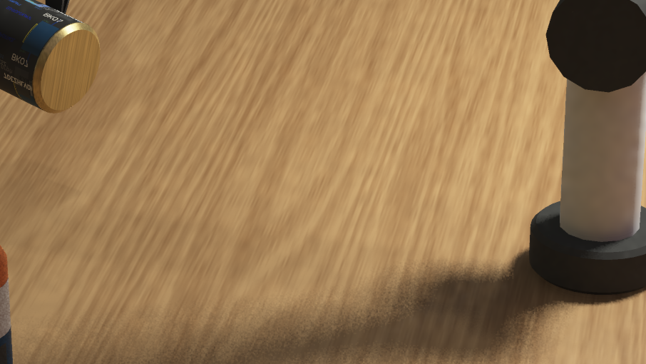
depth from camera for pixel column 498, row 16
about 2.38 metres
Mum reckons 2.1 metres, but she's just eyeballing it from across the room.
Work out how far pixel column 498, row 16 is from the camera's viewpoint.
about 2.38 metres
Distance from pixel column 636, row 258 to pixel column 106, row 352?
about 0.39 metres
